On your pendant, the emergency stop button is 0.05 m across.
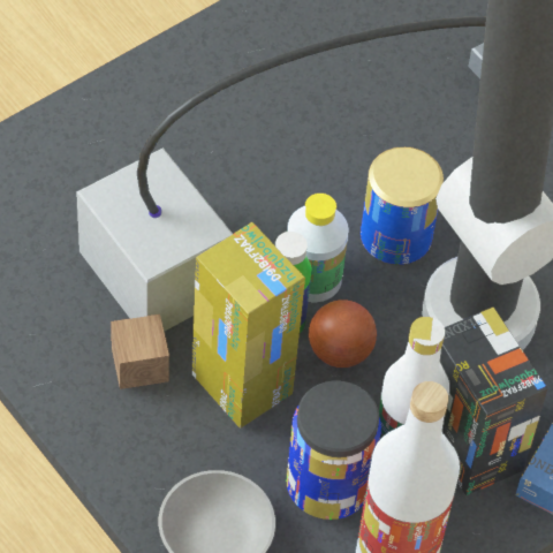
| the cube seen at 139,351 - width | 0.05 m |
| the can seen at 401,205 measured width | 0.07 m |
